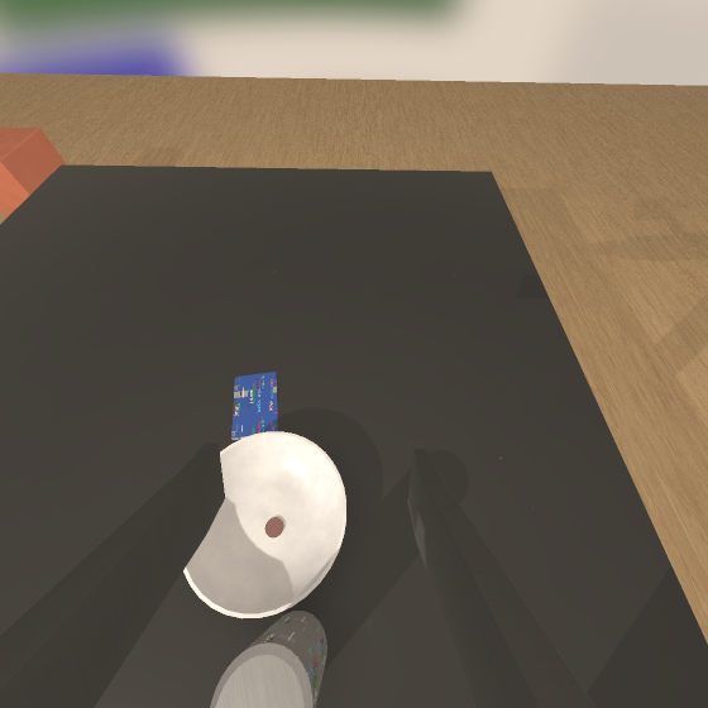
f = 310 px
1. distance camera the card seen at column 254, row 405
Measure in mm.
390
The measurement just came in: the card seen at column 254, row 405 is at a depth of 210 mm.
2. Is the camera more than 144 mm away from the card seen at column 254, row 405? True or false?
true
